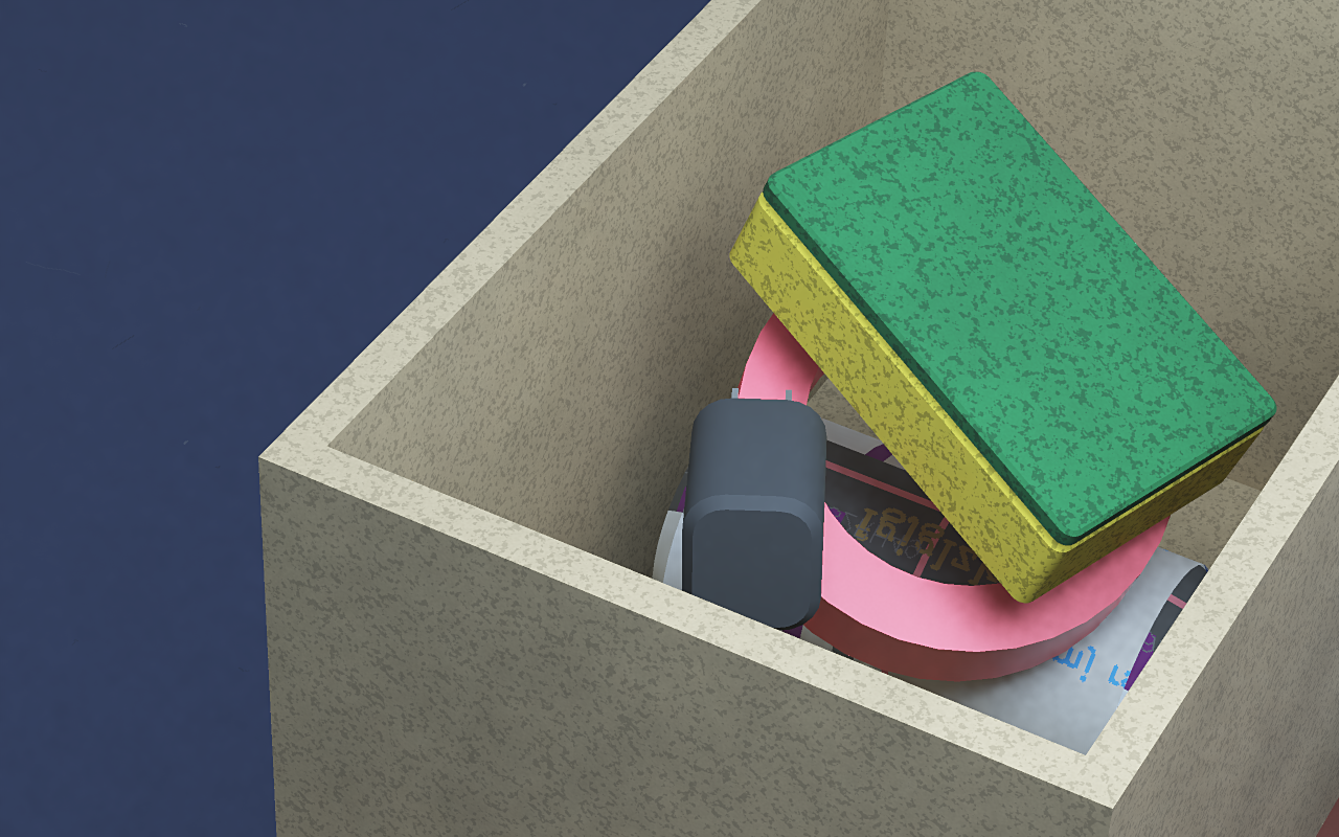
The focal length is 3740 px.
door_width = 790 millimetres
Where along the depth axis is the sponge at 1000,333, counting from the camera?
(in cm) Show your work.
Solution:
Actual span ≈ 7.9 cm
Edges: (873, 431), (1119, 225)
Apparent span = √((1119 − 873)² + (431 − 225)²) = 321 px
Depth = focal length × actual span ÷ apparent span = 3740 × 7.9 ÷ 321 = 92.0 cm
